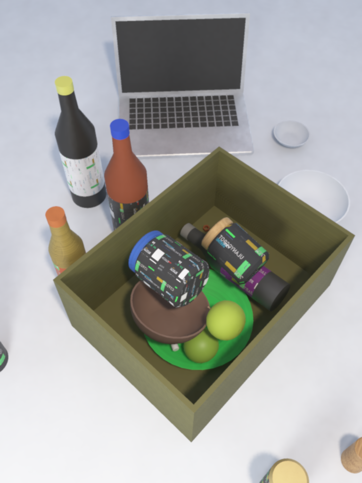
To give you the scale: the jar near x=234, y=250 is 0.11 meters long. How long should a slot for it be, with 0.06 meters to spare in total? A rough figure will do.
Going by the figure you gave, it's 0.17 meters.

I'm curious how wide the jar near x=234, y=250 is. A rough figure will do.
0.07 meters

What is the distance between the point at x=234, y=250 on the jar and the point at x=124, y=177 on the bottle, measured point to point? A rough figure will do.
It comes to 0.23 meters.

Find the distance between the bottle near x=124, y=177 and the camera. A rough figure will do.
That's 0.88 meters.

